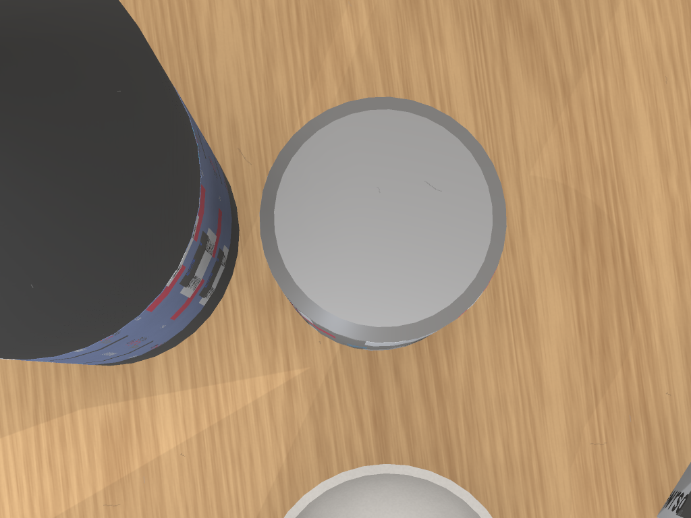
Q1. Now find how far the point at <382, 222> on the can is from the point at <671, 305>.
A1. 15.8 cm

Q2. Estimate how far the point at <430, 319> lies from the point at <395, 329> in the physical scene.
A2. 1 cm

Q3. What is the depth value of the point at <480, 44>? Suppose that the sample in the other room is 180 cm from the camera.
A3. 59.8 cm

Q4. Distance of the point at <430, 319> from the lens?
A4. 47 cm

